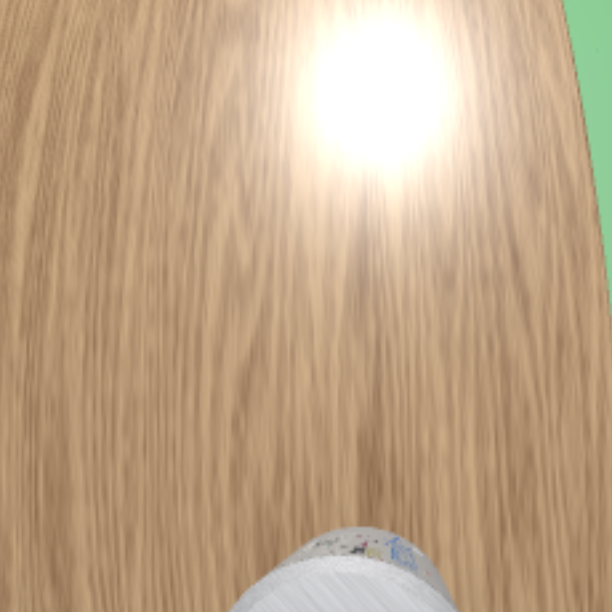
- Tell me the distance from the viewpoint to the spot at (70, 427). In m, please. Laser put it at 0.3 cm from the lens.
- 0.3 cm can't be right. It looks like about 0.3 m.
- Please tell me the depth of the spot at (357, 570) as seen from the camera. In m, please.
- The camera is 0.17 m from the spot at (357, 570).
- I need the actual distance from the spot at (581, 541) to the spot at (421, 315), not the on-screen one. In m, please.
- Roughly 0.12 m.
